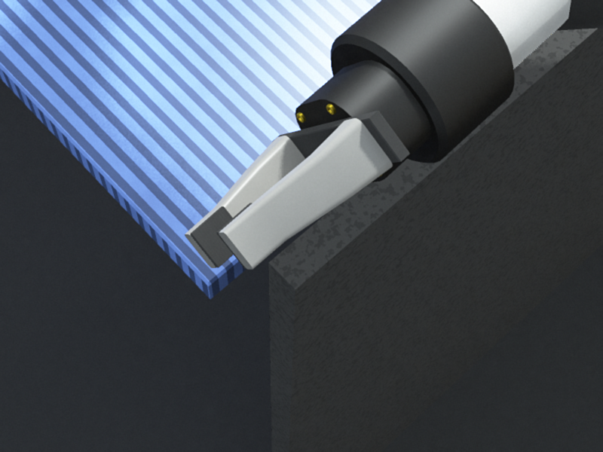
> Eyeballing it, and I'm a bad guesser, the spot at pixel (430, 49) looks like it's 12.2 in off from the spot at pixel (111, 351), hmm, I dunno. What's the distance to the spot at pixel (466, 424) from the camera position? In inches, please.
approximately 55.8 in
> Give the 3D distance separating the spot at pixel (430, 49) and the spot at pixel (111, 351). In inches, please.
approximately 38.8 in
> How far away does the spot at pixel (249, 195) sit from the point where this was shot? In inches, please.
approximately 21.9 in
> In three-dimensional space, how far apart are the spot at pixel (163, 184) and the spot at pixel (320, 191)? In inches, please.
approximately 14.7 in
